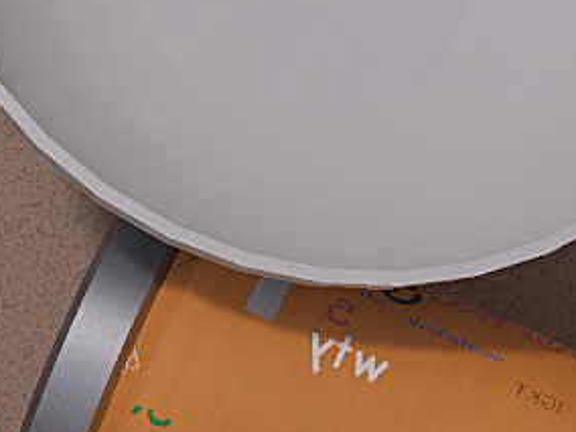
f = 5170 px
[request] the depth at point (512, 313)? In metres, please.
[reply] 1.107m
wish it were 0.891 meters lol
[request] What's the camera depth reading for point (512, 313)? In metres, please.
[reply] 1.107m
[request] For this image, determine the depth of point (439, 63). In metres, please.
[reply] 1.082m
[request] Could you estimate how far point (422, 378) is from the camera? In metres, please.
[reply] 1.027m
